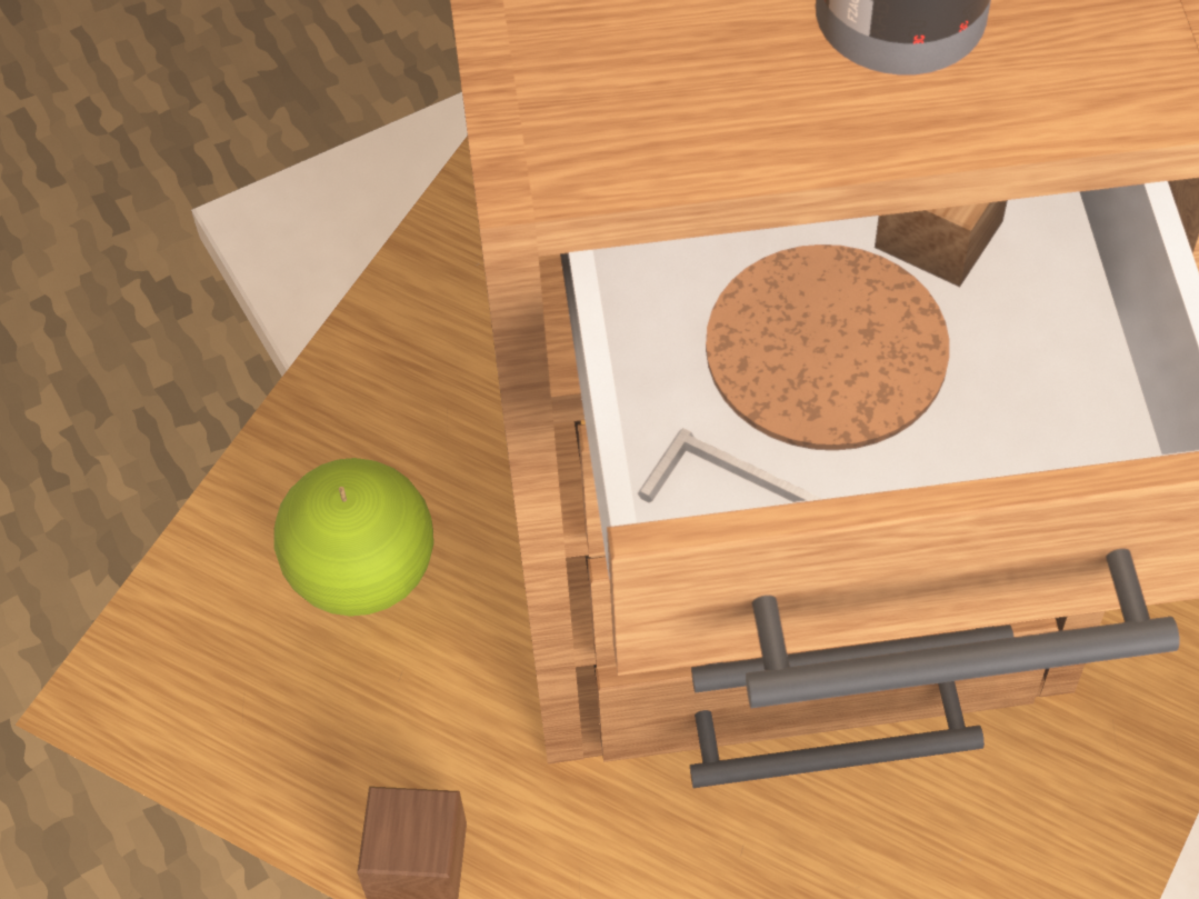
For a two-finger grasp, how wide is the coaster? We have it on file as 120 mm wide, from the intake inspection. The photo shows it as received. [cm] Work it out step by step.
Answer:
Physical size = 12.0 cm (as stated)
There's nothing to calculate: the width is 12.0 cm.
